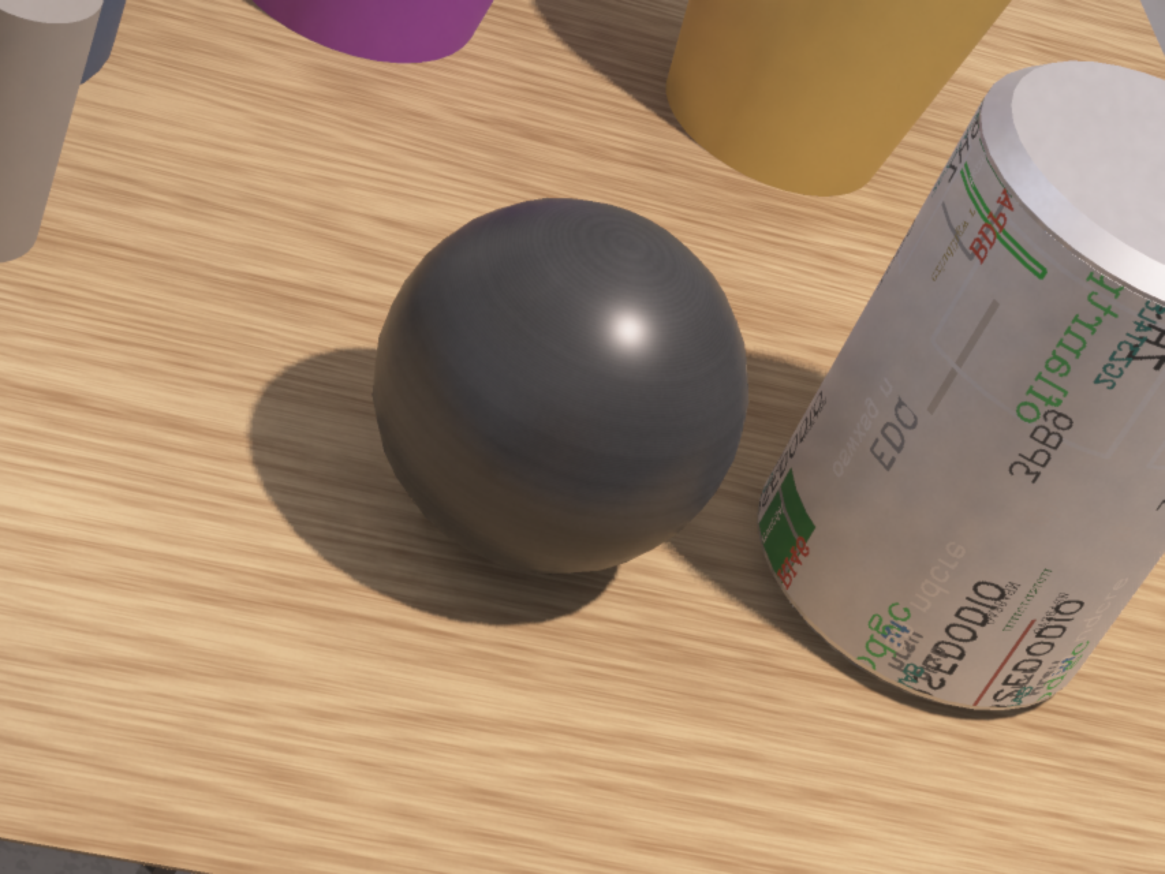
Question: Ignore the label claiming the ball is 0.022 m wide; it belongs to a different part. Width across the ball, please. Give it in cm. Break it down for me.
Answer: Distance from the camera ~ 45.3 cm
Endpoints: (373, 385), (747, 385)
Span in the image = 747 - 373 = 374 px
Focal length ~ 2490 px
Real span = distance from the camera * span in the image / focal length = 45.3 * 374 / 2490 = 6.8 cm
